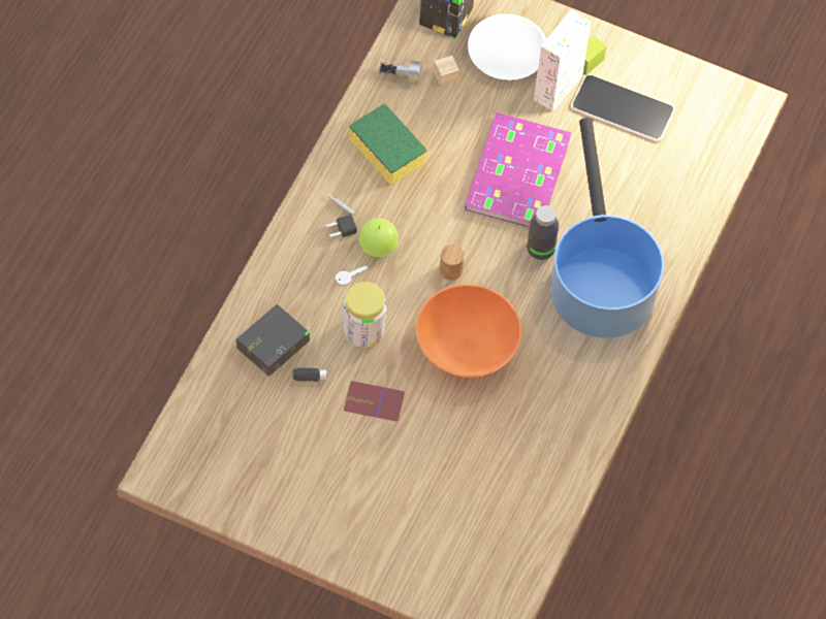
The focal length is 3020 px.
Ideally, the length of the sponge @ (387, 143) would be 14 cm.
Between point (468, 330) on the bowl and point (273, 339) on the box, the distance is 31 cm.
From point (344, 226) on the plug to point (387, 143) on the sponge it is 16 cm.
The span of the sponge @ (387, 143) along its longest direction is 12 cm.
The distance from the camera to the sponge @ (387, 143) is 482 cm.
